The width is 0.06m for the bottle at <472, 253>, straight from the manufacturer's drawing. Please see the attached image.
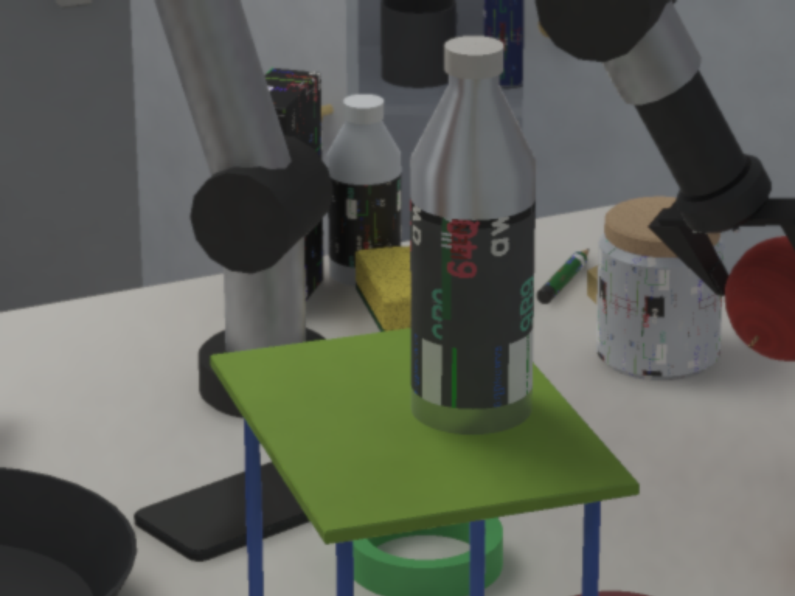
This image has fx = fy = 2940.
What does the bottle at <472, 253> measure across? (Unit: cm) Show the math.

Physical size: about 6.0 cm (given)
No estimate is needed, so the answer is 6.0 cm.
